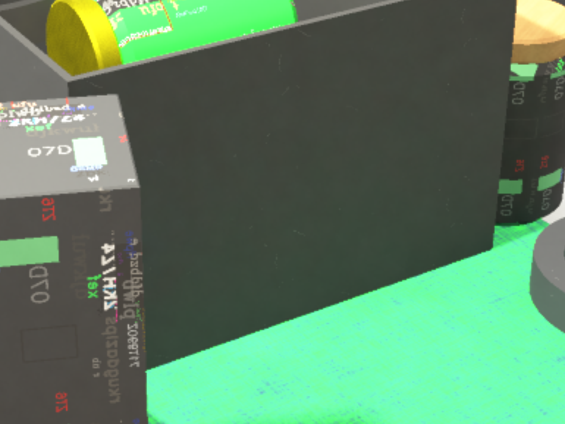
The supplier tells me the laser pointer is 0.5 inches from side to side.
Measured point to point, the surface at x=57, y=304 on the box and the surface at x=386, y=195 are 11.9 inches apart.
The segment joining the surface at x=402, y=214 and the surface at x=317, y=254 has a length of 2.2 inches.
